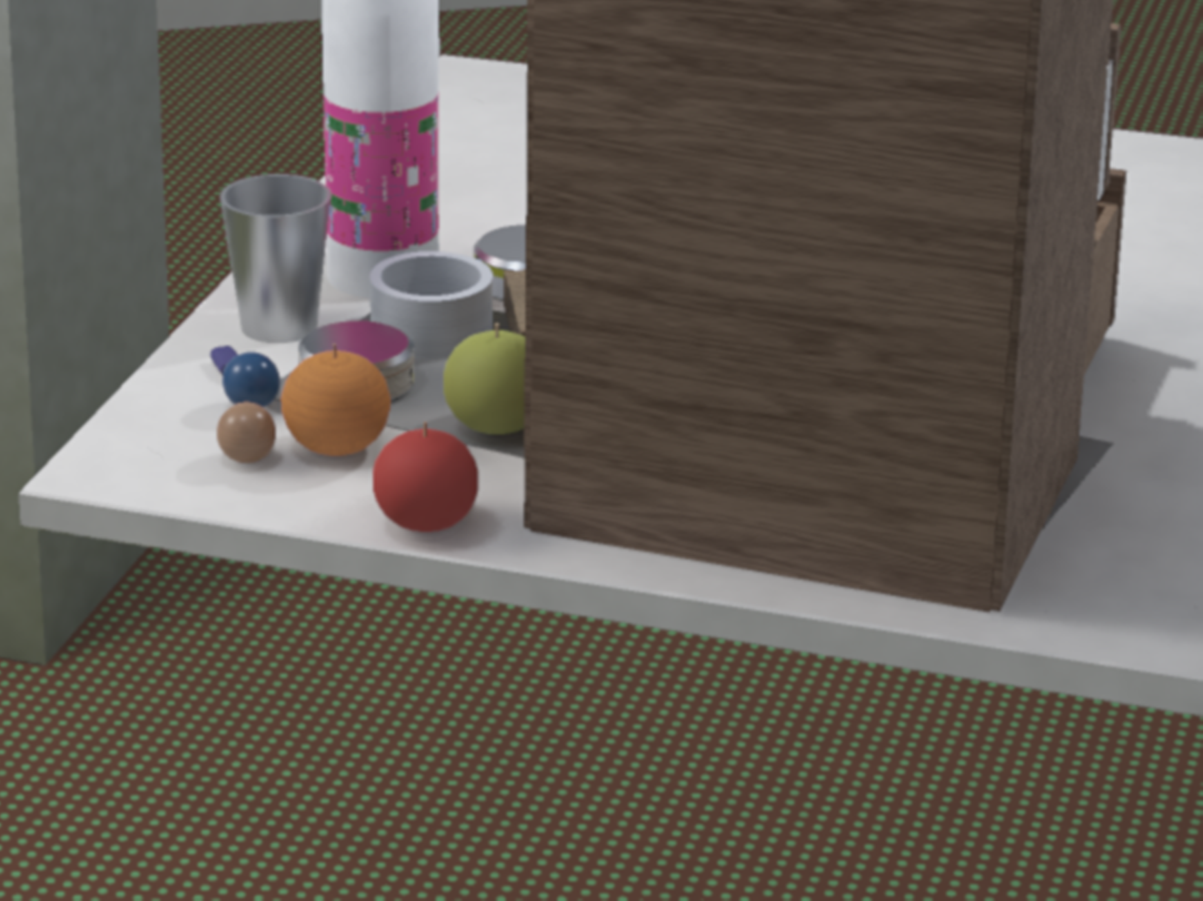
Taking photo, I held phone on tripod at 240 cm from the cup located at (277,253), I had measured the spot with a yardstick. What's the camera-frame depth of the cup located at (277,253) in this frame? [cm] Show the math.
Depth = 240.0 cm (your figure)
Answer: 240.0 cm
